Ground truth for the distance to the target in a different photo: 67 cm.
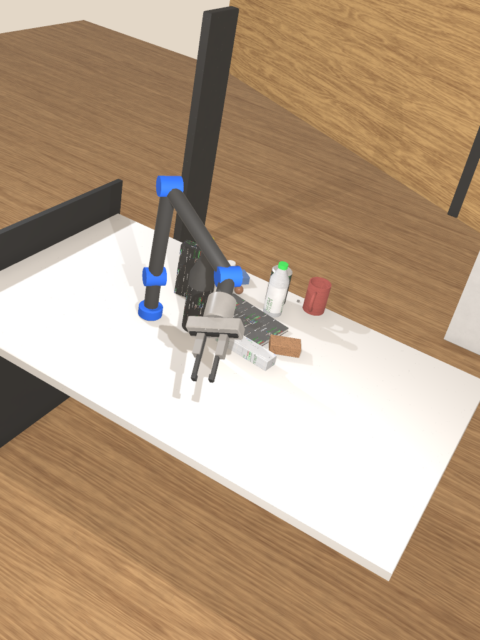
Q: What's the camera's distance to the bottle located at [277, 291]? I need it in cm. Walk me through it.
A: Actual size ≈ 5.8 cm
Edges: (268, 287), (286, 291)
Apparent size = √((286 − 268)² + (291 − 287)²) = 18 px
Focal length ≈ 730 px
Distance from the camera = focal length × actual size / apparent size = 730 × 5.8 / 18 = 235.2 cm
